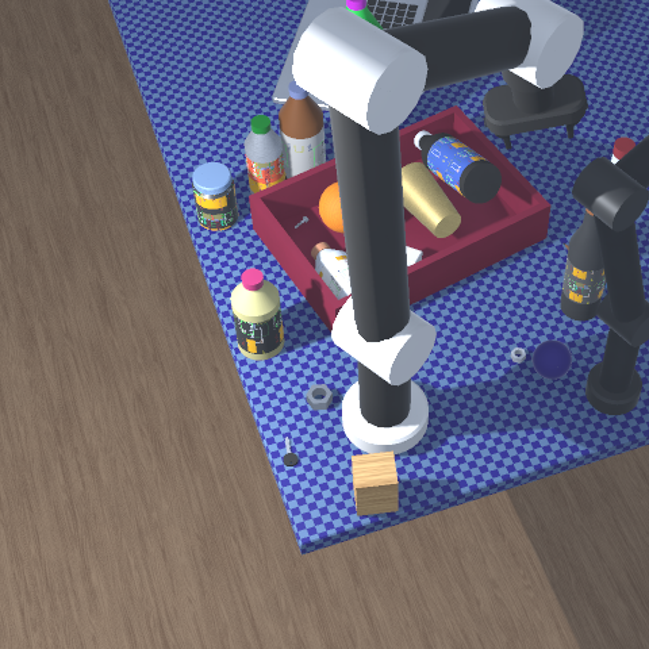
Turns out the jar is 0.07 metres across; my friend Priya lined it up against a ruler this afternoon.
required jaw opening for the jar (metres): 0.07
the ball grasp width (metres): 0.06
